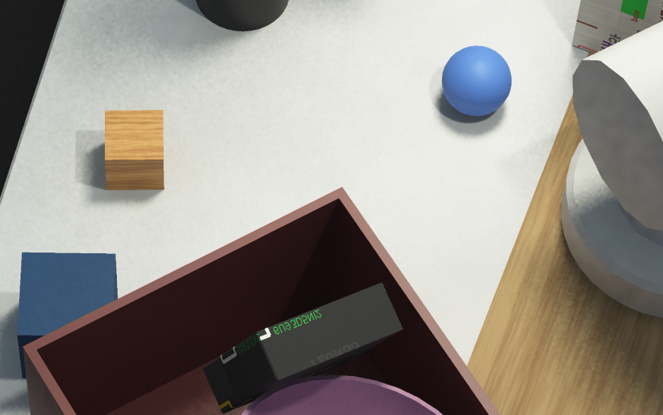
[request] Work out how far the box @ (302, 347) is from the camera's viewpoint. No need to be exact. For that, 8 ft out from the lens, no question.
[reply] 8 ft.
